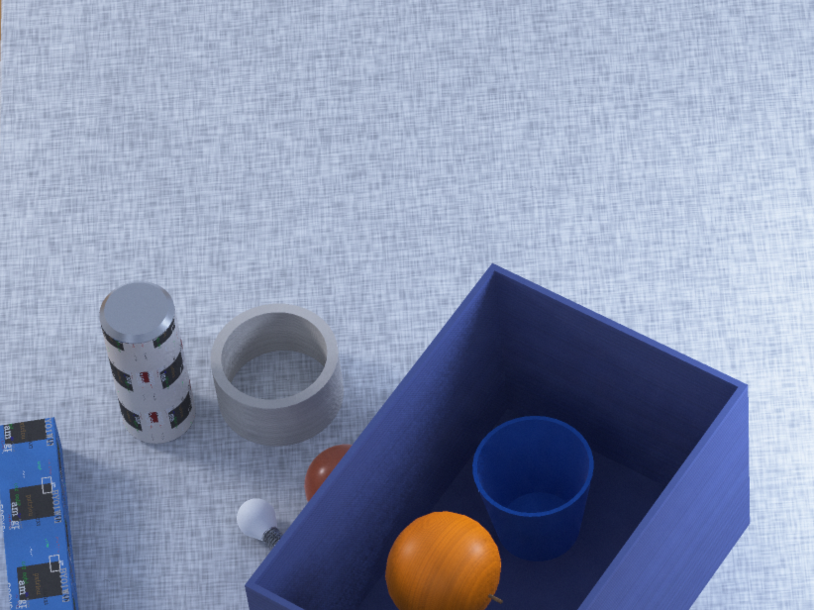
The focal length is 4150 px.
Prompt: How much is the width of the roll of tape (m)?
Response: 0.09 m

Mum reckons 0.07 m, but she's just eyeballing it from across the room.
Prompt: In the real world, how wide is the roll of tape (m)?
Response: 0.09 m

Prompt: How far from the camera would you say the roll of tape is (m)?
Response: 3 m

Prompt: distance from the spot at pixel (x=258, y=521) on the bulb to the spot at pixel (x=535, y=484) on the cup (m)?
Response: 0.19 m

